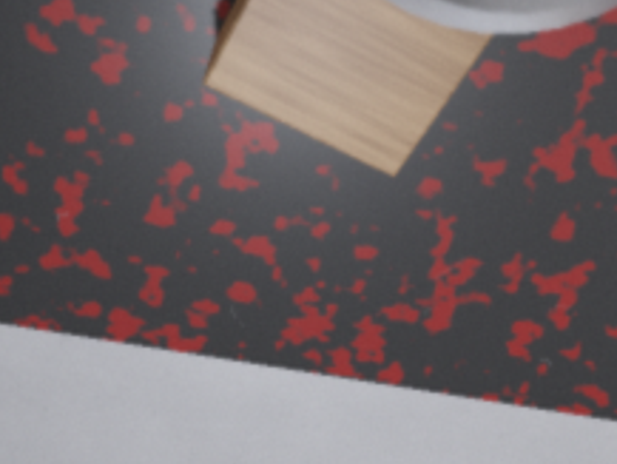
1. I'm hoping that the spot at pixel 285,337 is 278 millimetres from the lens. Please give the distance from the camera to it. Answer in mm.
About 305 millimetres from the camera.
